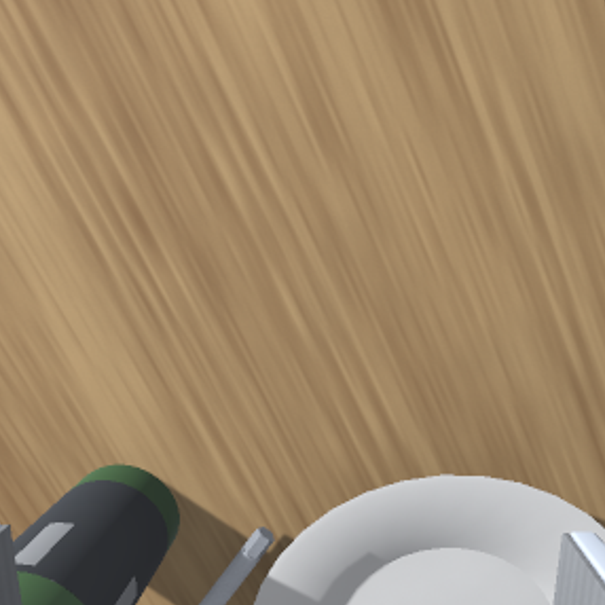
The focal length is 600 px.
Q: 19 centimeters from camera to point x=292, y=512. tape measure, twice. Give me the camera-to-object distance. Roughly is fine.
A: The stated value is 19 centimeters.
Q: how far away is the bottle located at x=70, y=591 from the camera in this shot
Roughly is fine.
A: 13 centimeters from the camera.
